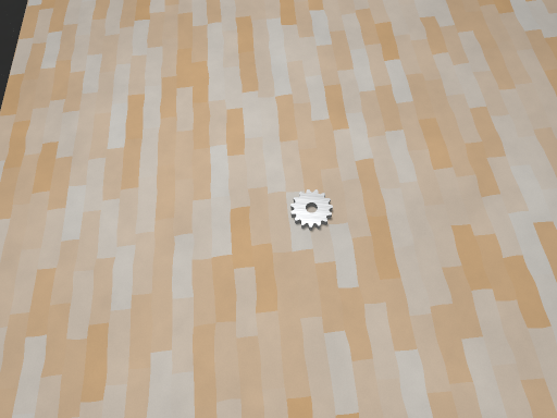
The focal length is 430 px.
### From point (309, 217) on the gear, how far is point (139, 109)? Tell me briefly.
Estimated: 22.3cm.

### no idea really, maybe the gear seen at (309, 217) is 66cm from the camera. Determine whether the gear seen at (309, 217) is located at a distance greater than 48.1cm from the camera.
no

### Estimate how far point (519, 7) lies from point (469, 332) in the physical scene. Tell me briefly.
Around 38.3cm, point to point.

